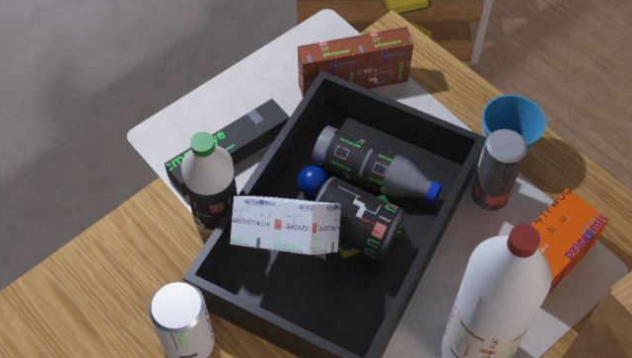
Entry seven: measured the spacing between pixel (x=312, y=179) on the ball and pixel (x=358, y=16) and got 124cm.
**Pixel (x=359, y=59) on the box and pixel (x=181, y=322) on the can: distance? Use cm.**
Roughly 49cm

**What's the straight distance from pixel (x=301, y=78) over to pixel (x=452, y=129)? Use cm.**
Roughly 25cm

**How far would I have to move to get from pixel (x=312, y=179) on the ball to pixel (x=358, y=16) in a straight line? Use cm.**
124cm

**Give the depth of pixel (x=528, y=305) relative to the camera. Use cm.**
Roughly 87cm

